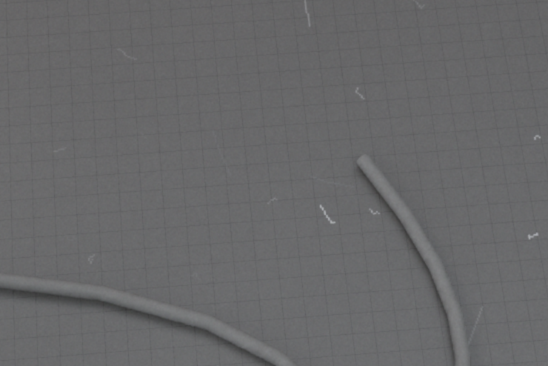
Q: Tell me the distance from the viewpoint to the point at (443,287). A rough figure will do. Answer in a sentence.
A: The point at (443,287) is at a depth of 75 cm.
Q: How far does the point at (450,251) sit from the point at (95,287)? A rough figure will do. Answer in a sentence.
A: The segment joining the point at (95,287) and the point at (450,251) has a length of 15 cm.
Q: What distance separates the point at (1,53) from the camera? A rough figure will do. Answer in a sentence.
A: The distance from the camera to the point at (1,53) is 81 cm.
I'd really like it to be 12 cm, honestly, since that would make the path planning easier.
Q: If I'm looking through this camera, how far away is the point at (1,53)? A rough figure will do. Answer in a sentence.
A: The point at (1,53) sits 81 cm from the camera.
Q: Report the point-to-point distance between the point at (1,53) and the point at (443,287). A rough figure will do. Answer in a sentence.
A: Between the point at (1,53) and the point at (443,287), the distance is 22 cm.
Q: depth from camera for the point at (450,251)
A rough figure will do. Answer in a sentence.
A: The depth of the point at (450,251) is 76 cm.
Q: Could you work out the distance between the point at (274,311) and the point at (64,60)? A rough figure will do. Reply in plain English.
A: Straight-line distance, the point at (274,311) to the point at (64,60): 15 cm.
